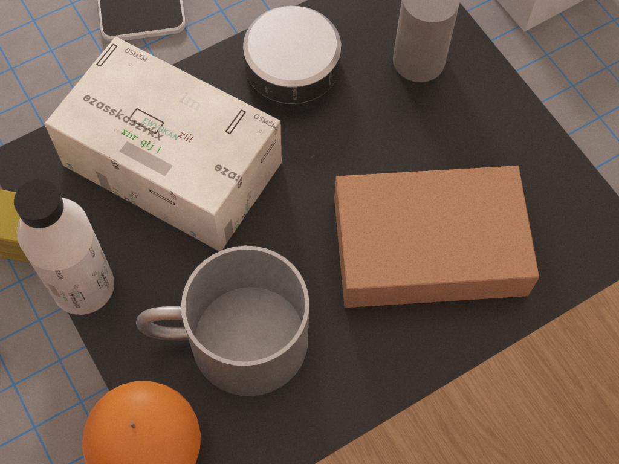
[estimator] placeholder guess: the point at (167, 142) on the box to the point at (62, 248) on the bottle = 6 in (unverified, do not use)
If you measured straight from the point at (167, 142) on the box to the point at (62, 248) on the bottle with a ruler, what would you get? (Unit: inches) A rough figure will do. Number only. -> 5
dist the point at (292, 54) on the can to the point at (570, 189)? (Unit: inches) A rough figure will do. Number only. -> 10
